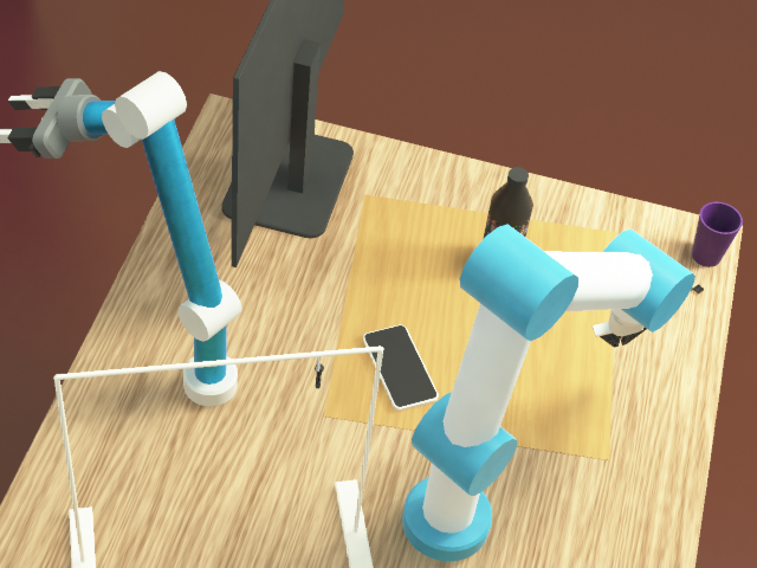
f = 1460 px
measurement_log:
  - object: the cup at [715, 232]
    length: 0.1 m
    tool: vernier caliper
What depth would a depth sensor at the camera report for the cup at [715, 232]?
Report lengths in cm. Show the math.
Real size ≈ 10.0 cm (given)
Edge pixels: (698, 263), (727, 205)
Size in the image = sqrt((727 - 698)^2 + (263 - 205)^2) = 65 px
Distance = focal length * real size / size in the image = 1460 * 10.0 / 65 = 224.6 cm
